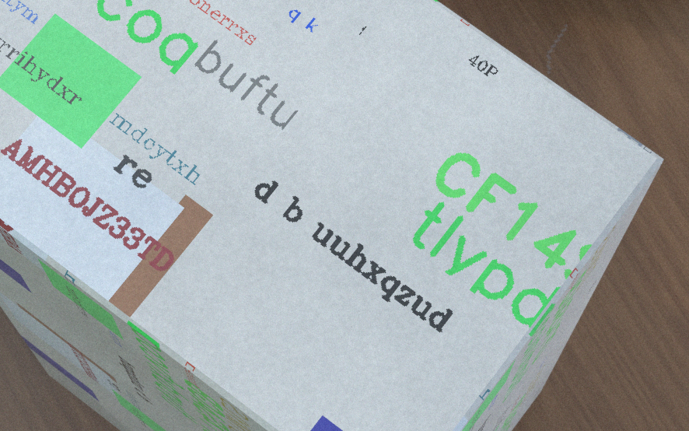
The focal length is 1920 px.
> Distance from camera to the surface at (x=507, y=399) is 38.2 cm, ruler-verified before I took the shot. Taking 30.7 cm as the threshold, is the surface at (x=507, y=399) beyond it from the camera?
yes
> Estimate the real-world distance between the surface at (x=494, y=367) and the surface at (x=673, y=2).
26.2 cm
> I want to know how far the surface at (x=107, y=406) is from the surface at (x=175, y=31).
17 cm
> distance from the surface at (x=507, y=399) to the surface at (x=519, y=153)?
7.5 cm
